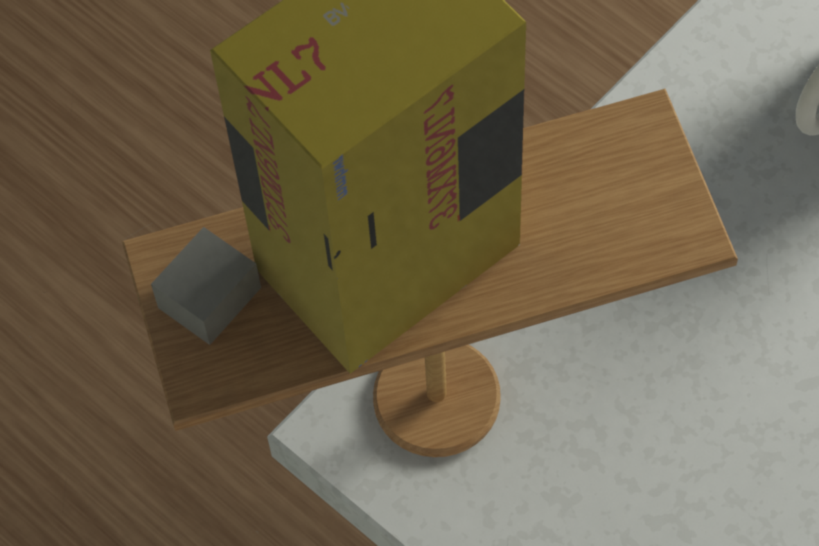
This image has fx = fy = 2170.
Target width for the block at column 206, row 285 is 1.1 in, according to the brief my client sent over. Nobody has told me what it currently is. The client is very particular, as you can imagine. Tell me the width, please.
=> 1.4 in
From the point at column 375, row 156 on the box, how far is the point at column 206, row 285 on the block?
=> 6.1 in
